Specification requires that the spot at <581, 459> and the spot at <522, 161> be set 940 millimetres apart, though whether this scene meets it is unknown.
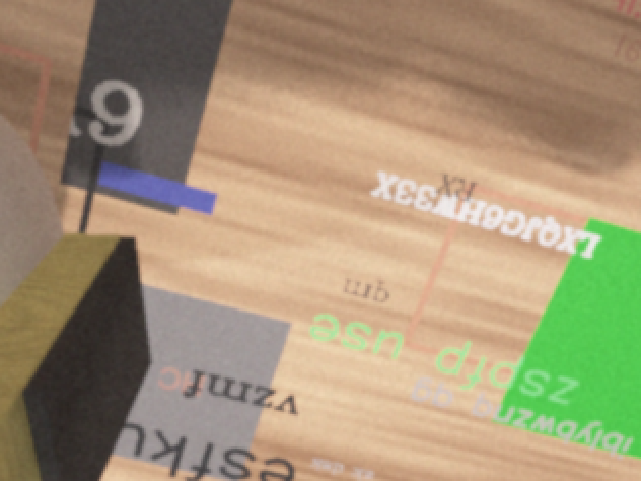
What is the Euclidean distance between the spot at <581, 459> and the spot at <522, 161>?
Estimated: 84 millimetres.
